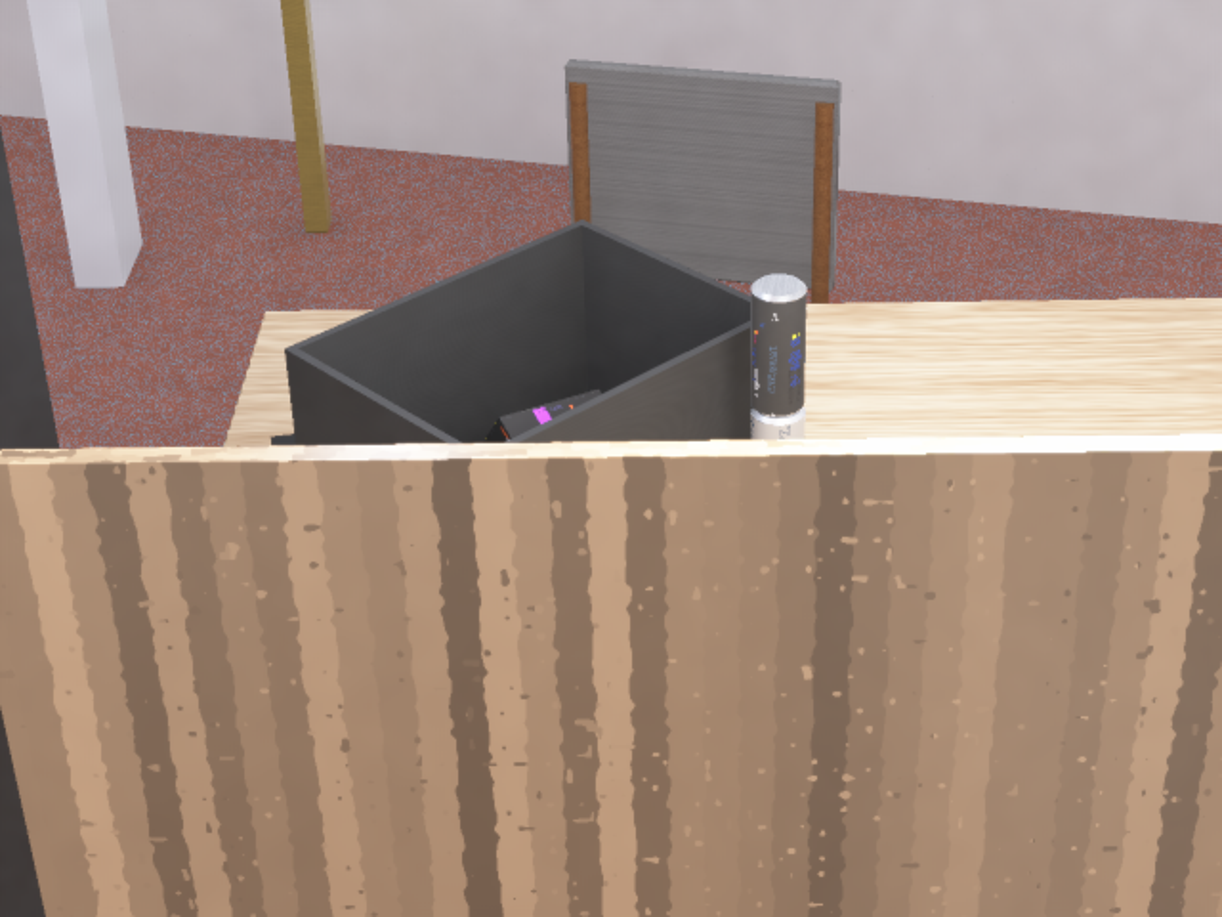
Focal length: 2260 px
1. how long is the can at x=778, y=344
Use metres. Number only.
0.14
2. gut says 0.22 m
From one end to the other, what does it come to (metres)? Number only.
0.14
